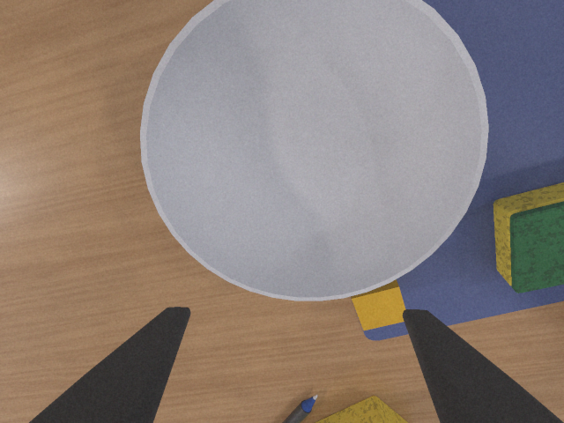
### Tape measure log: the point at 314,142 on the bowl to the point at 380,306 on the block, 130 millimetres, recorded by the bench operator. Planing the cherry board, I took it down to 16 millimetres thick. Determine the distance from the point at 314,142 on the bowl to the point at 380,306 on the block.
130 millimetres

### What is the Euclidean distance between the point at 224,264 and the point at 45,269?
183 millimetres

